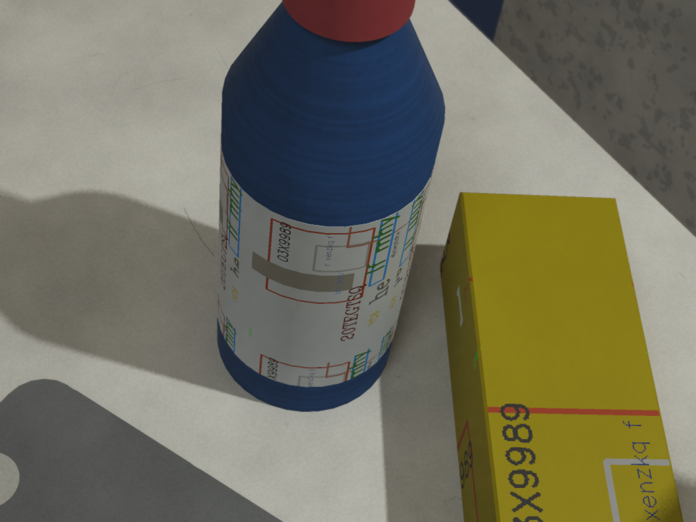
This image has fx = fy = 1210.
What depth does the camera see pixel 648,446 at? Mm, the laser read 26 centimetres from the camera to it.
26 centimetres

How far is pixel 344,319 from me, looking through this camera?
around 26.3 centimetres

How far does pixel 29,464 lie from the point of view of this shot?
around 27.8 centimetres

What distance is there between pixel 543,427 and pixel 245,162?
around 8.8 centimetres

